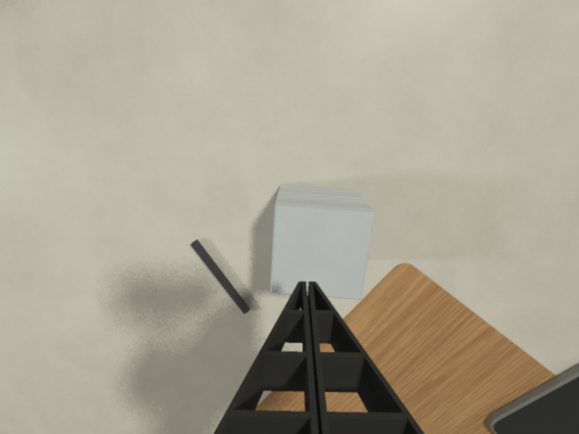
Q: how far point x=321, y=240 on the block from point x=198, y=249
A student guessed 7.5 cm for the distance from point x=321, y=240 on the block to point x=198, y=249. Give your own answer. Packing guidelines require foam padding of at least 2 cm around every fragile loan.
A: approx 10.4 cm
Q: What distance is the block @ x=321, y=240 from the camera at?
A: Close to 17.9 cm.
